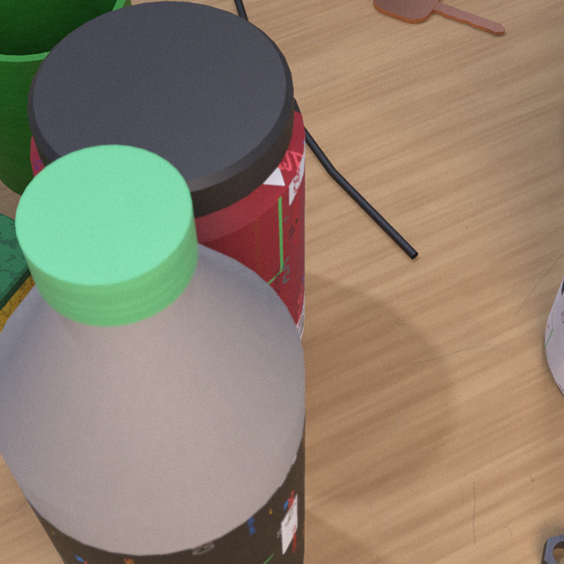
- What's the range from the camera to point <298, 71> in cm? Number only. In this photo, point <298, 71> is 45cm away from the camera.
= 45
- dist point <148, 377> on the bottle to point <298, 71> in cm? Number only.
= 28.5
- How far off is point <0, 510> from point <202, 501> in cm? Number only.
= 16
